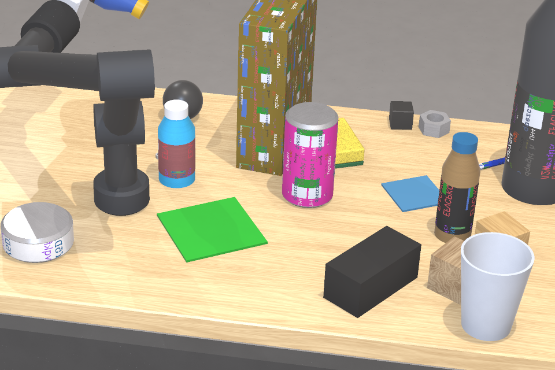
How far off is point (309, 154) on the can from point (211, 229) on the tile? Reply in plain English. Somewhere around 0.15 m.
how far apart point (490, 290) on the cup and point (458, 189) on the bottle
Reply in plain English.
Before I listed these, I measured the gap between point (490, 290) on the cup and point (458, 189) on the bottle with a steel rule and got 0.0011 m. 0.0011 m can't be right. It looks like about 0.19 m.
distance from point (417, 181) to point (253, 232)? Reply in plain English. It's about 0.25 m.
